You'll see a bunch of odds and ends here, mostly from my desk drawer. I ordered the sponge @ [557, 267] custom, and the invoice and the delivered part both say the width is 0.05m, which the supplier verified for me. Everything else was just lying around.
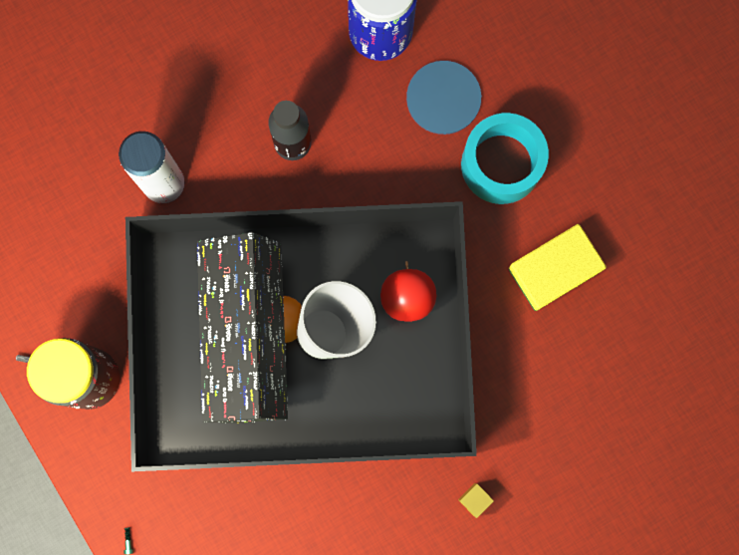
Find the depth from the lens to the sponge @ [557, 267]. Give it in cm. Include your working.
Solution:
True span = 5.0 cm (as stated)
Edge pixels: (543, 245), (570, 289)
Span in the image = √((570 − 543)² + (289 − 245)²) = 52 px
Focal length ≈ 1010 px
Distance = focal length × true span ÷ span in the image = 1010 × 5.0 ÷ 52 = 97.1 cm
